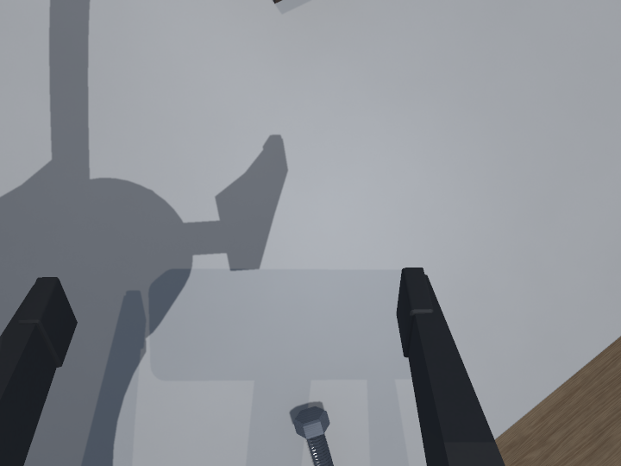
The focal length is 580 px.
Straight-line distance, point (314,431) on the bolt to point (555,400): 107 centimeters.
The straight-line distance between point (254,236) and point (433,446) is 18.1 centimeters.
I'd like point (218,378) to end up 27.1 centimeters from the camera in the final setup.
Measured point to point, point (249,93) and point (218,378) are 14.3 centimeters apart.
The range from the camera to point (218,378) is 29.6 centimeters.
